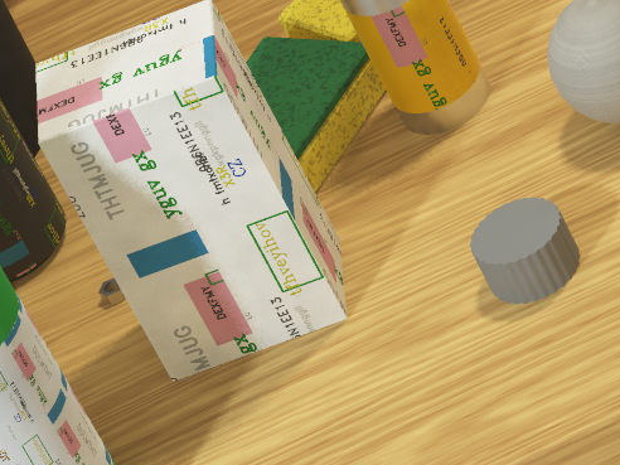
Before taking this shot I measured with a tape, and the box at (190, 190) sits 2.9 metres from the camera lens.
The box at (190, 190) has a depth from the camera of 2.9 metres.
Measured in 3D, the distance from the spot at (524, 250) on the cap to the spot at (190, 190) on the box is 0.16 metres.
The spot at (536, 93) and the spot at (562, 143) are 0.05 metres apart.
